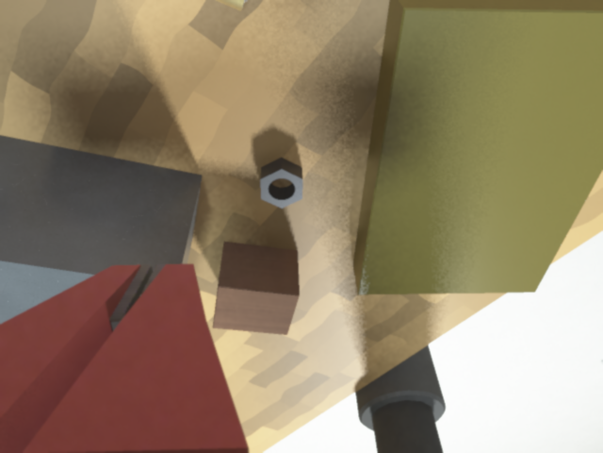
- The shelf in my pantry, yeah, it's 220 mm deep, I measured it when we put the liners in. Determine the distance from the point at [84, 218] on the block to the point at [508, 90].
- 221 mm
